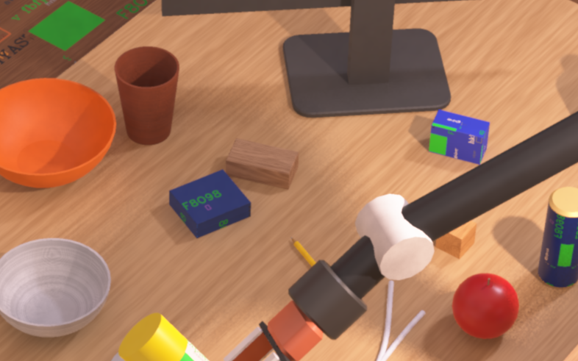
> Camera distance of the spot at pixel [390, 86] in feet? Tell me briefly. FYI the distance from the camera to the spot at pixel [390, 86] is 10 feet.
The stated value is 10 feet.
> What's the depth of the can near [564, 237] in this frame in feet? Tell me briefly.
It's 8.9 feet away.
